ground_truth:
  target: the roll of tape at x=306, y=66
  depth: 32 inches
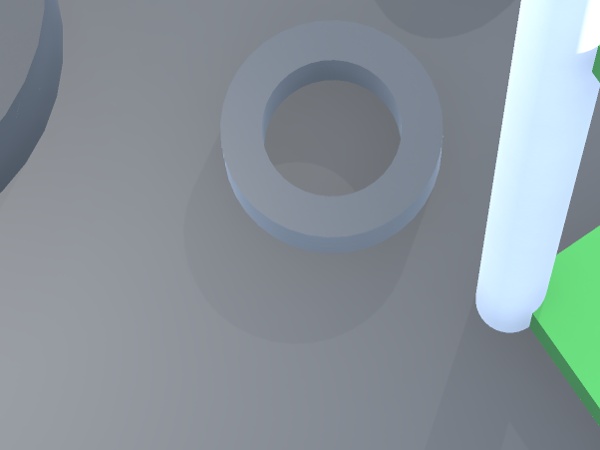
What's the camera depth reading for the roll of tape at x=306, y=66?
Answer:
32 inches
